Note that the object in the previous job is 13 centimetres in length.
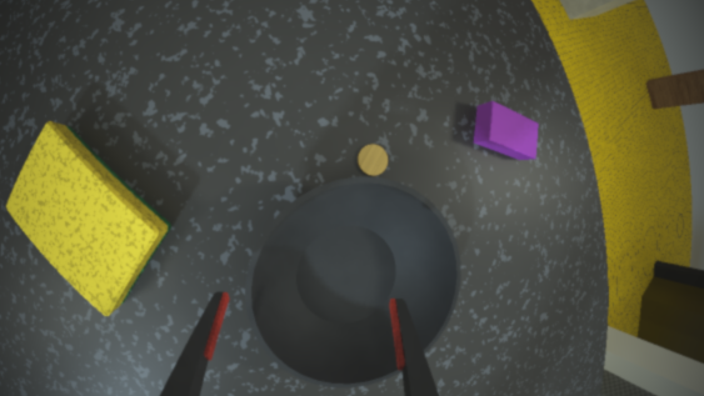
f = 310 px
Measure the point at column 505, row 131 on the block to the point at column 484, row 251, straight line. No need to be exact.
They're about 9 centimetres apart.

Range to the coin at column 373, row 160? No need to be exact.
I'd estimate 19 centimetres.

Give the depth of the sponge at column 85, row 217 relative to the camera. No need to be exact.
The depth is 12 centimetres.

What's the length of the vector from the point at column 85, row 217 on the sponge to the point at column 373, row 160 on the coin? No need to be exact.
17 centimetres or so.

